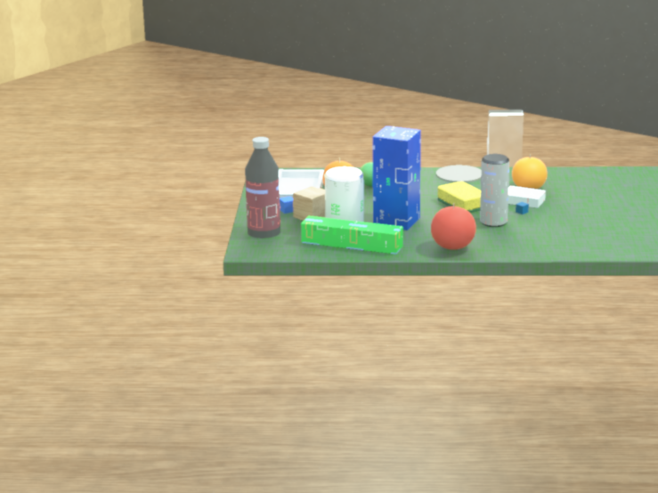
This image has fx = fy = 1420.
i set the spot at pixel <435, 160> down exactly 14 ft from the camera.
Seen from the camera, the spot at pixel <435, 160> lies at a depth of 14 ft.
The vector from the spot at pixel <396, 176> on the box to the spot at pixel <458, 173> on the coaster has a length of 1 ft.
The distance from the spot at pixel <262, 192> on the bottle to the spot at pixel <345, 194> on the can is 0.4 ft.
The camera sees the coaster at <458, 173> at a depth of 8.3 ft.
